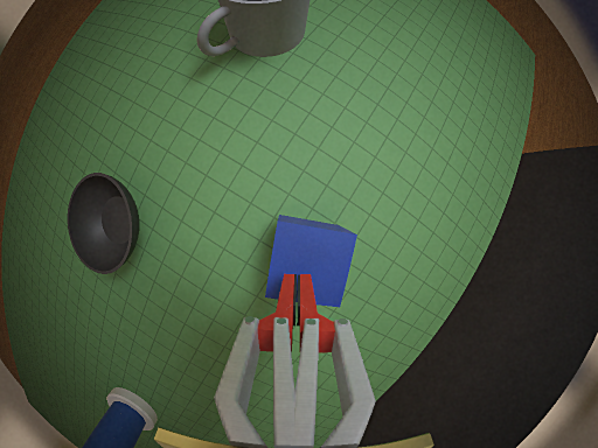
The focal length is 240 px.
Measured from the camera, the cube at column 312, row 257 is 165 millimeters away.
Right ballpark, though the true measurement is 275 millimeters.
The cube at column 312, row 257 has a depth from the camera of 275 millimeters.
